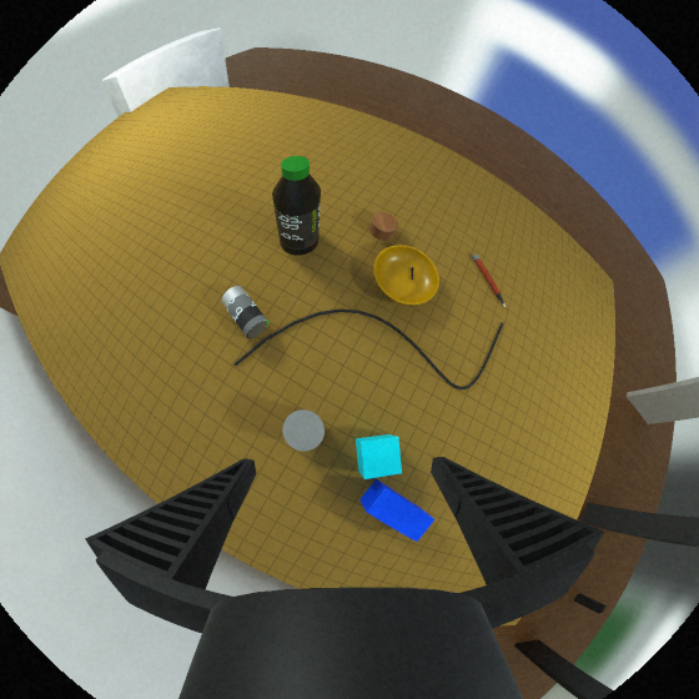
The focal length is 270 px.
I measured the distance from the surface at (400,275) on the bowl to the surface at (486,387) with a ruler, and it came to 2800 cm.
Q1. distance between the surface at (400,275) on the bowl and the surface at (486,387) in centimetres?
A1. That 2800 cm doesn't fit this picture. I'd estimate 20.2 cm.

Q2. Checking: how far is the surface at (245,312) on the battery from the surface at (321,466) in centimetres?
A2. about 20.2 cm

